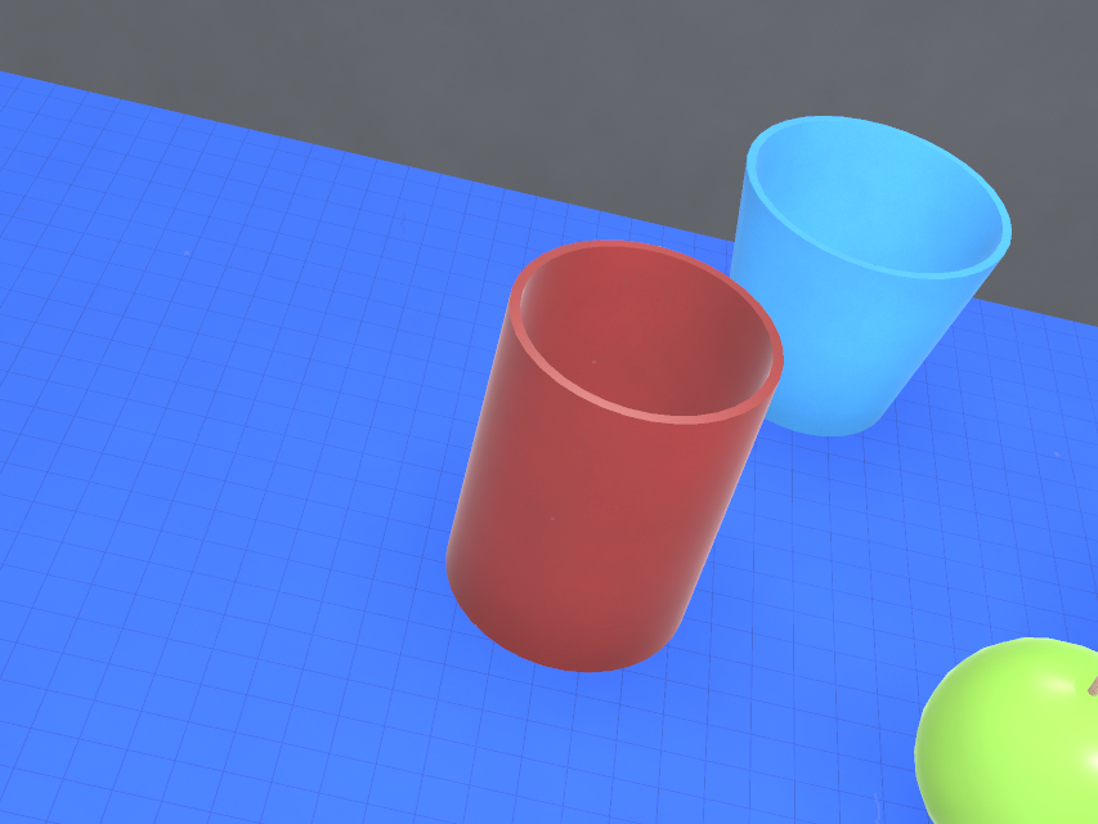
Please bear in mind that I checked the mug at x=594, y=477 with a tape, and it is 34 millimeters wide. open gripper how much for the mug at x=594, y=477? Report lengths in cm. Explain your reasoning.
True size = 3.4 cm (given)
Answer: 3.4 cm
